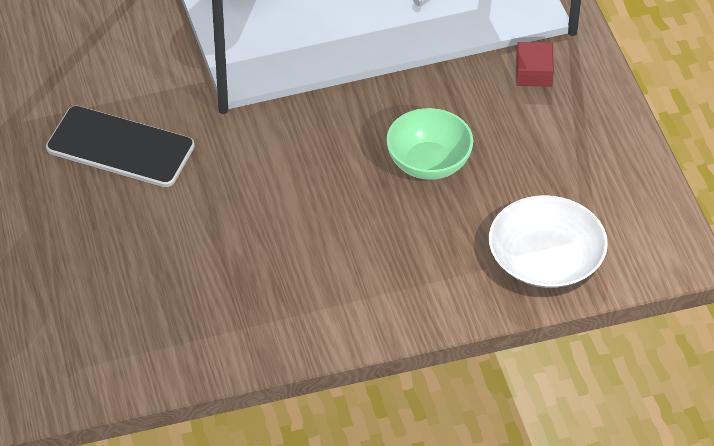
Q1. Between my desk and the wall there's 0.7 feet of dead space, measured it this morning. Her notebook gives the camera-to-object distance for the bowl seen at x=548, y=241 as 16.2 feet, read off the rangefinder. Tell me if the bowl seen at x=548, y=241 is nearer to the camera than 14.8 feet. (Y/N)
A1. N

